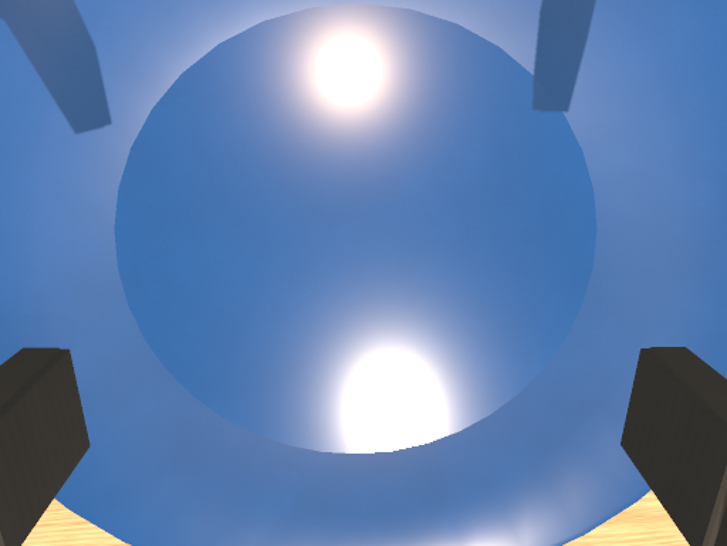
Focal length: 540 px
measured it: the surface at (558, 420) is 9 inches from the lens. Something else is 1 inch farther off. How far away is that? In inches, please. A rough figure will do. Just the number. 10
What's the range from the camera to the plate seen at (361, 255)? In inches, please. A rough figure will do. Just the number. 8
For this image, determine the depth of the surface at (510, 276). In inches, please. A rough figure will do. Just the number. 8
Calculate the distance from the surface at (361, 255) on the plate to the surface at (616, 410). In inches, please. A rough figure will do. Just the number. 5
